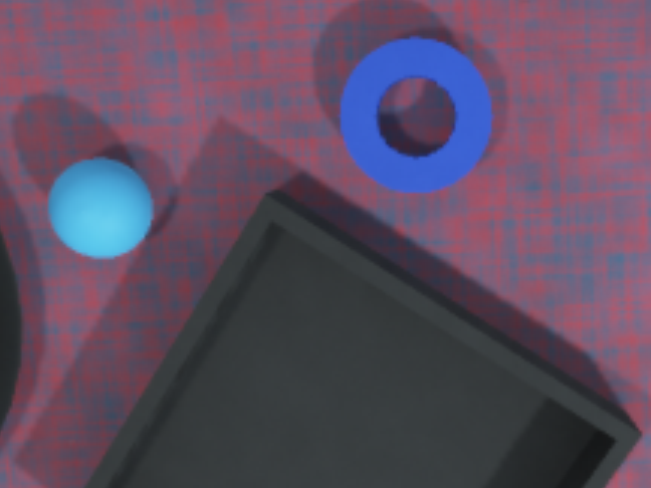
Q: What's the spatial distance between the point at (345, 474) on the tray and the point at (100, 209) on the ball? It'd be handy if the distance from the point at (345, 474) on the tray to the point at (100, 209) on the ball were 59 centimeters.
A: Just about 15.4 centimeters.
